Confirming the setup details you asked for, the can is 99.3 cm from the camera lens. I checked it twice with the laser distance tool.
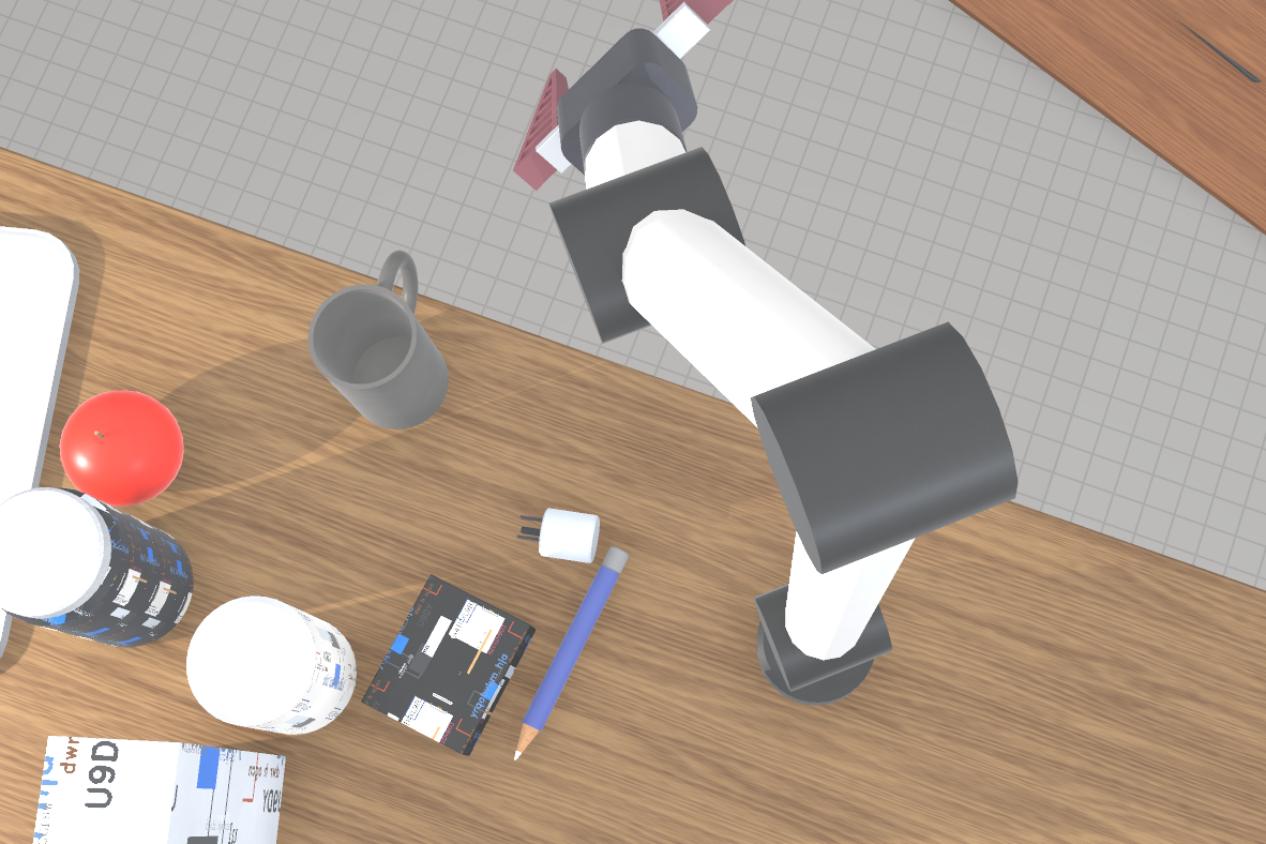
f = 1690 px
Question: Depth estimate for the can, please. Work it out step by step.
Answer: Distance = 99.3 cm (as stated)
No estimate is needed, so the answer is 99.3 cm.
